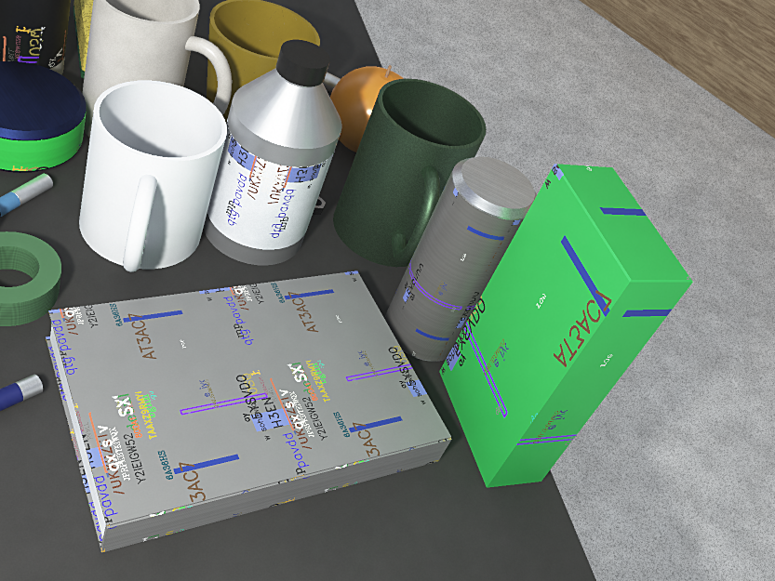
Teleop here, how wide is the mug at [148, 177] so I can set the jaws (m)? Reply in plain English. I'd estimate 0.074 m.
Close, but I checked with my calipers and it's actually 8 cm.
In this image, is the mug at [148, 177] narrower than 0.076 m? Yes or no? No.
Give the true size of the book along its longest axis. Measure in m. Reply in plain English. 0.209 m end to end.
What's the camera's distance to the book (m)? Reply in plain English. It's 0.514 m away.
